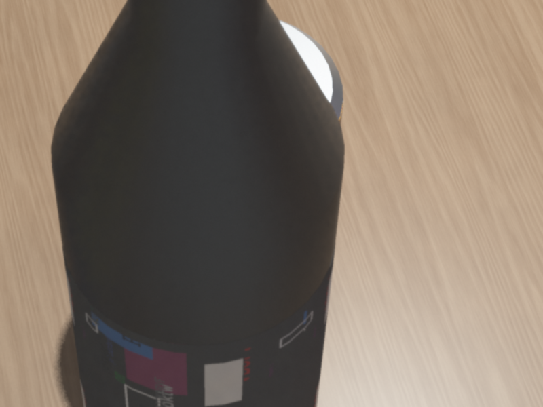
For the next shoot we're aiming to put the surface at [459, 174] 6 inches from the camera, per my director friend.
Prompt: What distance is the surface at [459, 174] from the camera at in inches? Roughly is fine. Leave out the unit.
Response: 25

